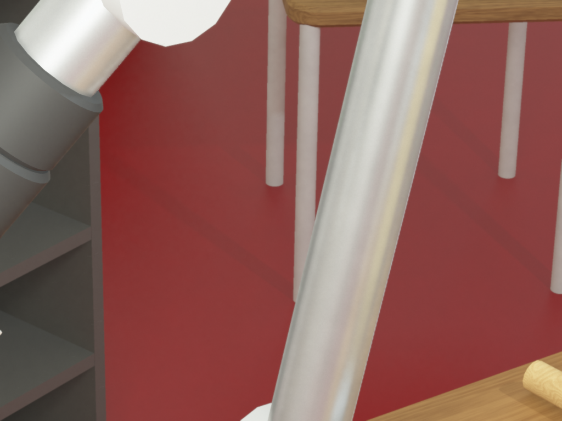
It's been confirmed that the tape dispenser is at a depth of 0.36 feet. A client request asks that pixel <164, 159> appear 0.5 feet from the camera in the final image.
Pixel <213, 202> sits 10.9 feet from the camera.
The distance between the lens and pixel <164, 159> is 11.3 feet.
